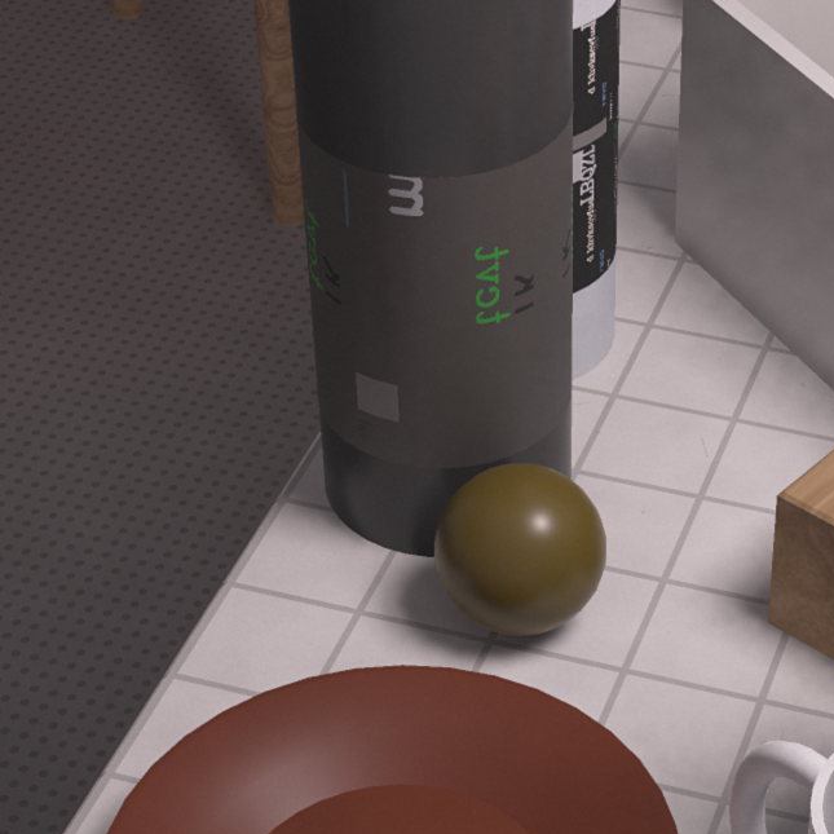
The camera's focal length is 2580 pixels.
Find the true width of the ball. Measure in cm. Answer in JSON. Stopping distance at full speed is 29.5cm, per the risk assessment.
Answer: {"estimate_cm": 5.5}
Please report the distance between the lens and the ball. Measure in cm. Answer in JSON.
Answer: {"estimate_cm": 82.2}
